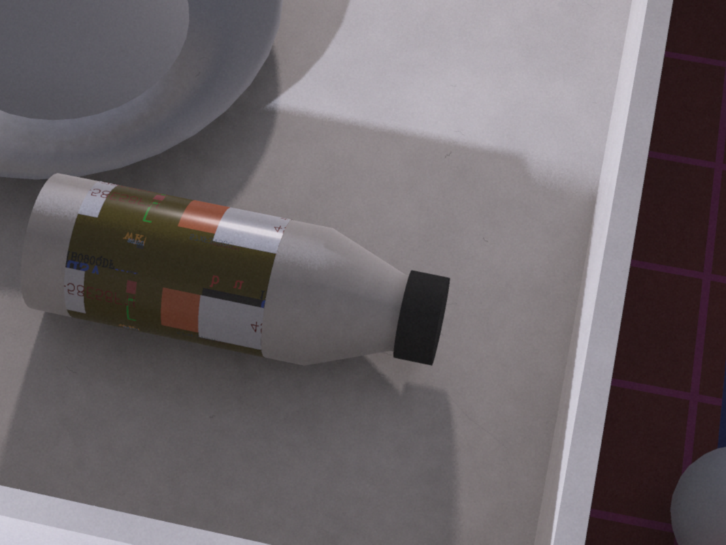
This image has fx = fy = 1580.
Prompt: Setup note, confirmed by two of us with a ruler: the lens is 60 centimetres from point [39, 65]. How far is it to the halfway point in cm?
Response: 30 centimetres

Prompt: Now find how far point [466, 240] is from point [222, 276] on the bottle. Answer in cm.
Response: 10.3 centimetres

